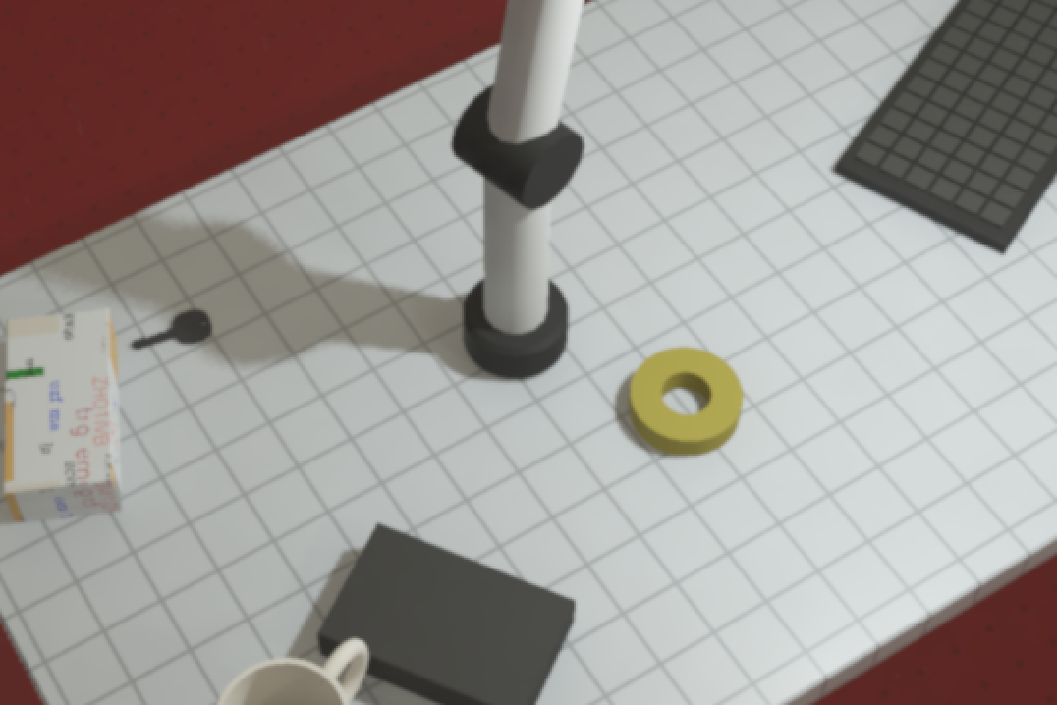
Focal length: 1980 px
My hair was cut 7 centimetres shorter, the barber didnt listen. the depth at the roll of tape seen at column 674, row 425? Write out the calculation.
Real size ≈ 7.1 cm
Edge pixels: (629, 402), (741, 402)
Apparent size = 741 - 629 = 112 px
Depth = focal length * real size / apparent size = 1980 * 7.1 / 112 = 125.5 cm
